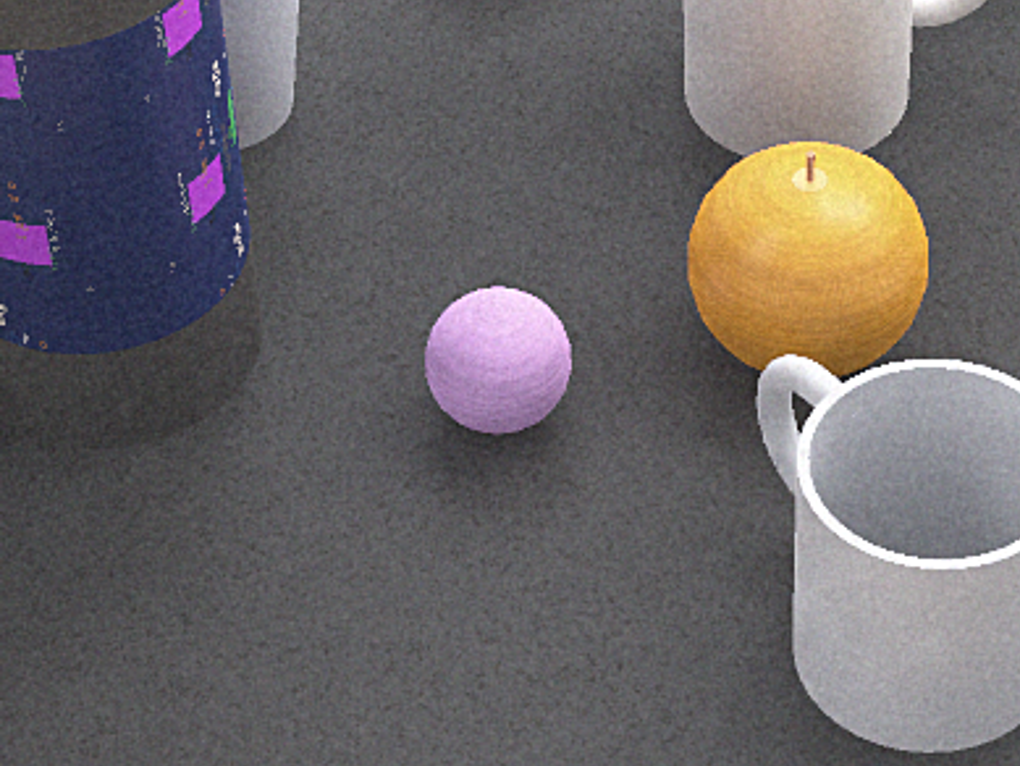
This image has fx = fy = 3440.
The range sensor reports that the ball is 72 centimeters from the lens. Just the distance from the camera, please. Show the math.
Depth = 72.0 cm, as given
So the depth is 72.0 cm.
